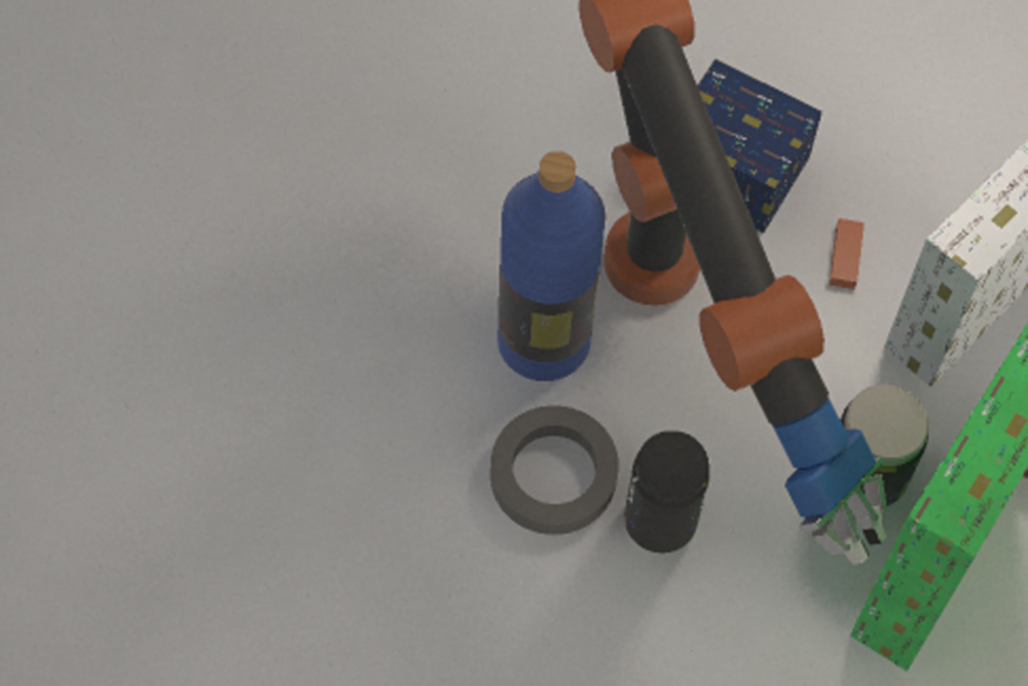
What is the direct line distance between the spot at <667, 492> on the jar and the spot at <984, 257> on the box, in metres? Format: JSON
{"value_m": 0.34}
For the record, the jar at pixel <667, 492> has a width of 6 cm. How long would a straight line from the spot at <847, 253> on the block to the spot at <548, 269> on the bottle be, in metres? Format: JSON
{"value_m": 0.36}
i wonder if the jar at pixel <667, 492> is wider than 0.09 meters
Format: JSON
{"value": false}
